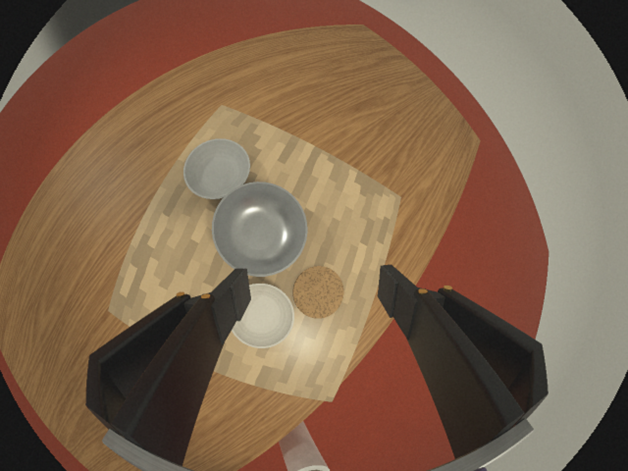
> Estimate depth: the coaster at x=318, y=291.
approximately 35 cm
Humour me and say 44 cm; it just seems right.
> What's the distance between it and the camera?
approximately 35 cm
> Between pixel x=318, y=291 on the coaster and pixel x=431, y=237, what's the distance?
approximately 31 cm
